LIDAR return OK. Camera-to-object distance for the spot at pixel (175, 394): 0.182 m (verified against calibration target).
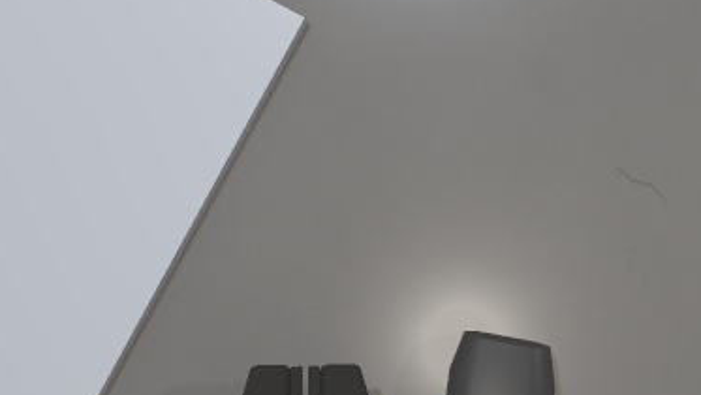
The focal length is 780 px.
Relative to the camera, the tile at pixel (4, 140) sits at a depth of 0.193 m.
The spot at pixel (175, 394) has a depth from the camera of 0.182 m.
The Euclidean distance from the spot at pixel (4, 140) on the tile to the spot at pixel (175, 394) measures 0.078 m.
